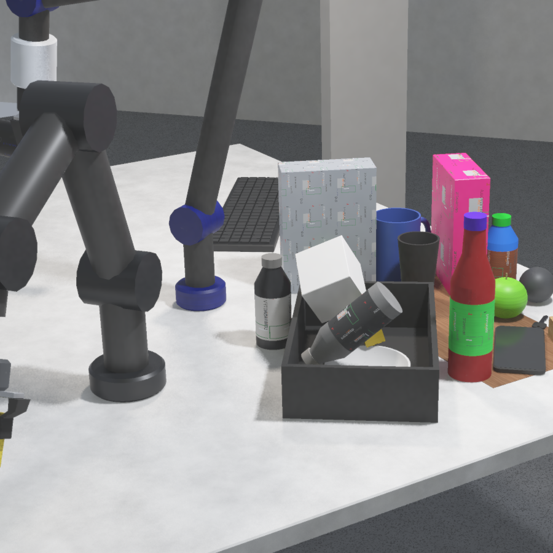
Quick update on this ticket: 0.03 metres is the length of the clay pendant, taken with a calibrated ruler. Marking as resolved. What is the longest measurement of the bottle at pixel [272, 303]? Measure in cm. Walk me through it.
Distance from the camera ~ 167.8 cm
Opposite edges: (271, 253), (274, 349)
Size in pixels = sqrt((274 - 271)**2 + (349 - 253)**2) = 96 px
Focal length ~ 1150 px
True size = distance from the camera * size in pixels / focal length = 167.8 * 96 / 1150 = 14.0 cm
